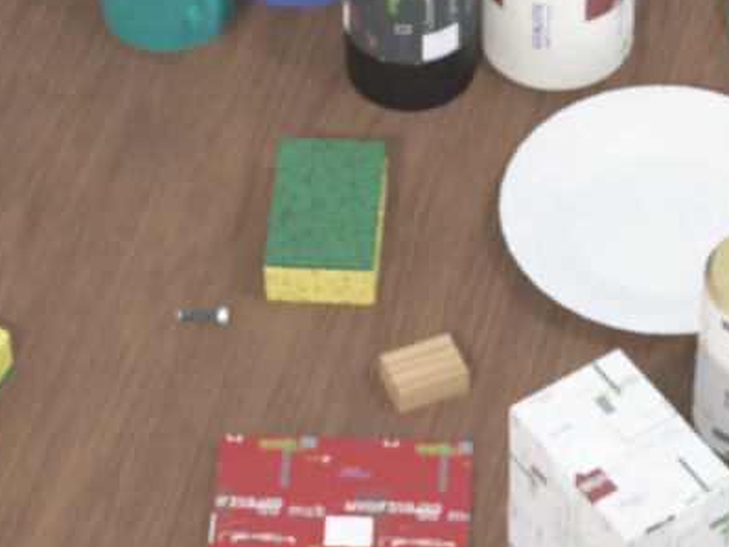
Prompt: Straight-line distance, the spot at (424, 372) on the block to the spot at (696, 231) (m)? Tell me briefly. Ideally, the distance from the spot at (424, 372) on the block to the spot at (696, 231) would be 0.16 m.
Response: It comes to 0.19 m.

